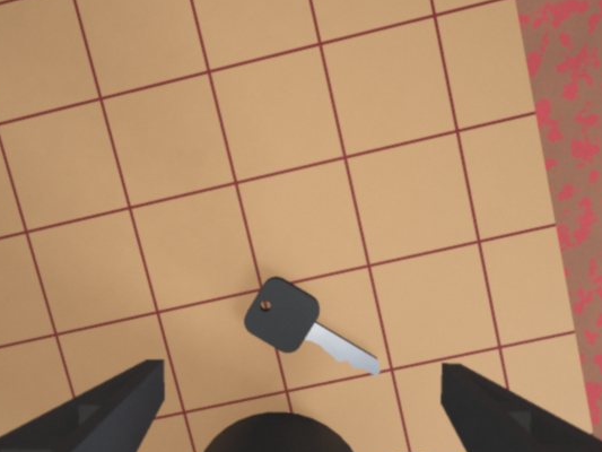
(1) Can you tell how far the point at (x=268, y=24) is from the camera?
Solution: 13.6 cm
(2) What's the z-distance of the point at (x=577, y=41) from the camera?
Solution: 13.7 cm
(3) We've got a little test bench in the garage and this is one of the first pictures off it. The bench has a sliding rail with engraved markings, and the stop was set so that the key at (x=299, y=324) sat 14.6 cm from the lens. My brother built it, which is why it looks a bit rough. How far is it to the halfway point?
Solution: 7.3 cm
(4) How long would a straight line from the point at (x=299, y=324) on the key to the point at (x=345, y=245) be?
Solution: 3.4 cm
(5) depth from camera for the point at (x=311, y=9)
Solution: 13.5 cm
